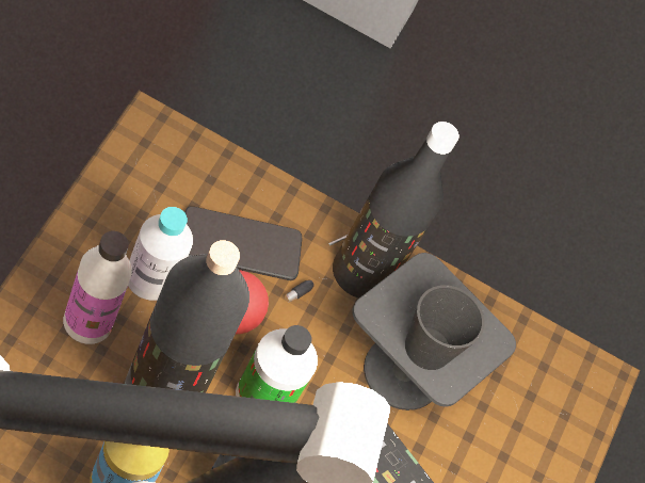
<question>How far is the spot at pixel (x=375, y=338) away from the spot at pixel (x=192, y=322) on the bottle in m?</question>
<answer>0.3</answer>
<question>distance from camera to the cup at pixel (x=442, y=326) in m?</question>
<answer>1.9</answer>
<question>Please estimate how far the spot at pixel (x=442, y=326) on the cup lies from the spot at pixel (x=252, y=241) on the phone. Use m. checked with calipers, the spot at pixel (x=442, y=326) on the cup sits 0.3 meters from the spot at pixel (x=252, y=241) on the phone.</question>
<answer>0.3</answer>
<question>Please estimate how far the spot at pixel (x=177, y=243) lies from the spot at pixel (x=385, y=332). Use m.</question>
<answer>0.3</answer>
